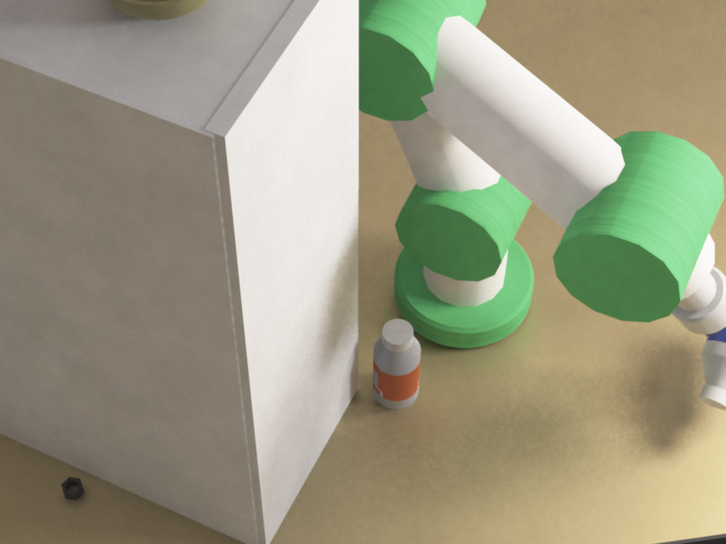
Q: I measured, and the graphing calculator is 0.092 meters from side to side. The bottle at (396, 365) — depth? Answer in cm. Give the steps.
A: Real size ≈ 4.4 cm
Endpoints: (374, 363), (419, 364)
Apparent size = √((419 − 374)² + (364 − 363)²) = 45 px
Focal length ≈ 1640 px
Distance = focal length × real size / apparent size = 1640 × 4.4 / 45 = 160.4 cm
